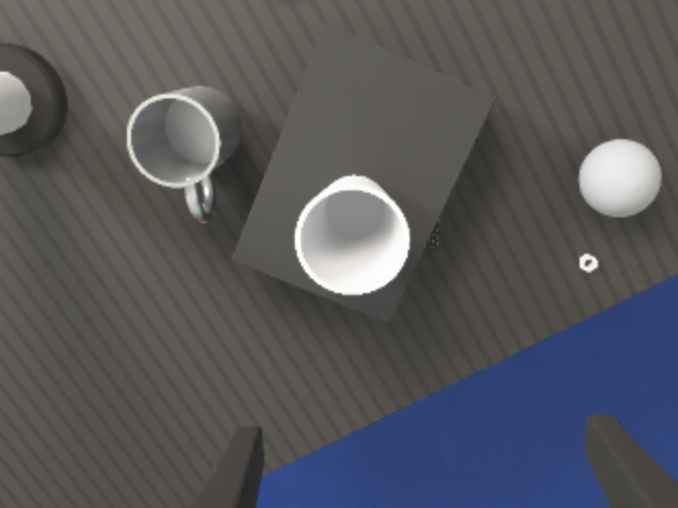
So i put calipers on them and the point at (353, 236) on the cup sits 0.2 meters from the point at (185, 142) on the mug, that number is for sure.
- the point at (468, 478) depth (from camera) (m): 1.776
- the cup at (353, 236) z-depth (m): 0.596
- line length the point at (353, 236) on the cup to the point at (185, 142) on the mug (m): 0.2
